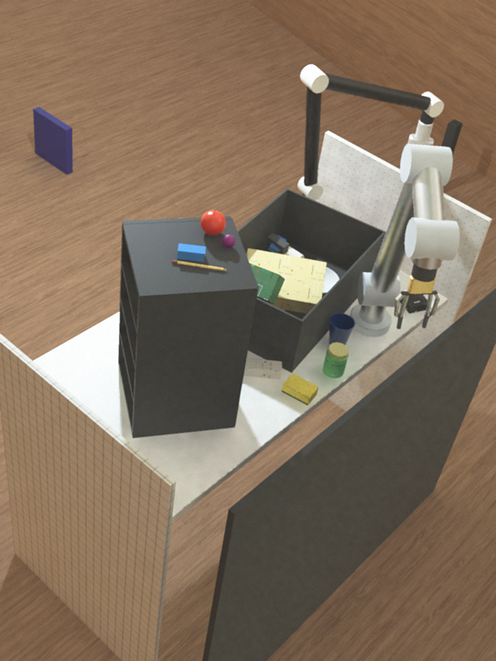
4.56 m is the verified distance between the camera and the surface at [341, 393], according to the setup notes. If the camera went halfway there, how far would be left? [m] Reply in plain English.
That would be 2.28 m.
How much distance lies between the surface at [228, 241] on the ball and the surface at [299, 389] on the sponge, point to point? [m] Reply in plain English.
I get 0.68 m.
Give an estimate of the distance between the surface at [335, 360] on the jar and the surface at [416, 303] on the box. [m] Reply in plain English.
0.58 m
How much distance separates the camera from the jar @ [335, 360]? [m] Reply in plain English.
3.18 m.
